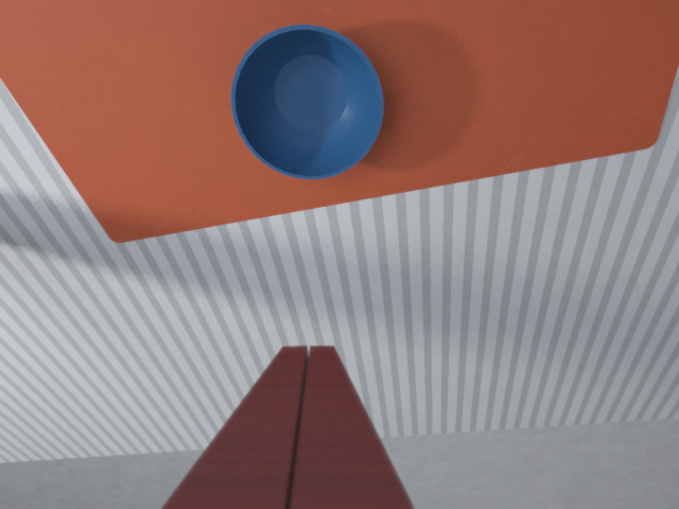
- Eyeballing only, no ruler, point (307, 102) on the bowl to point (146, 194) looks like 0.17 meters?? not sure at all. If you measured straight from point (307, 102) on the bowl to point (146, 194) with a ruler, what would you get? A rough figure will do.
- 0.18 meters or so.
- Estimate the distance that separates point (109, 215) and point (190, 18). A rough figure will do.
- 0.21 meters
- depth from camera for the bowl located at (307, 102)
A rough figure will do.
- Somewhere near 0.33 meters.
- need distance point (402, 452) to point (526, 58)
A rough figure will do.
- Straight line: 1.94 meters.
